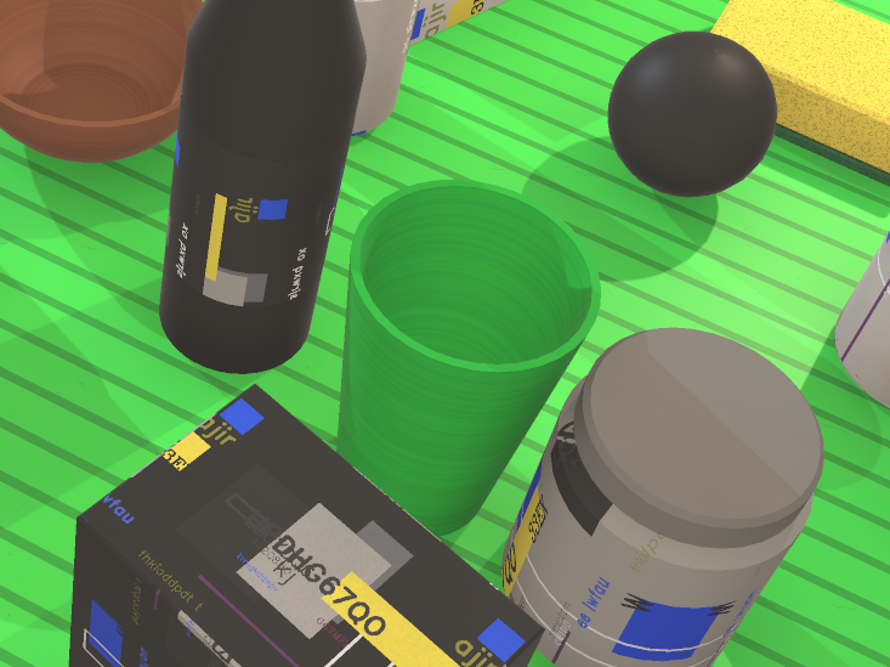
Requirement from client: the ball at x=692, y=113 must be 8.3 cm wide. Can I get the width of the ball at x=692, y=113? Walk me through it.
Distance from the camera ≈ 69.1 cm
Edge pixels: (632, 173), (752, 53)
Span in pixels = sqrt((752 - 632)^2 + (173 - 53)^2) = 170 px
Focal length ≈ 1640 px
True span = distance from the camera * span in pixels / focal length = 69.1 * 170 / 1640 = 7.2 cm
